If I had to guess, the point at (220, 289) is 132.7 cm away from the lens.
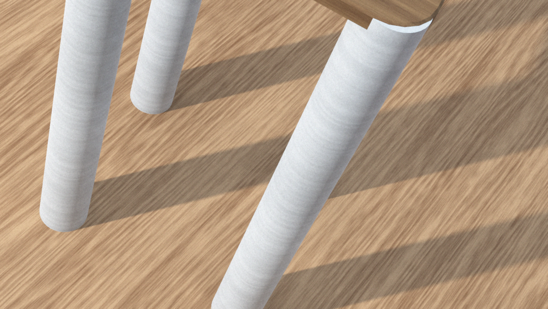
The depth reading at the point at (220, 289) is 50.6 cm.
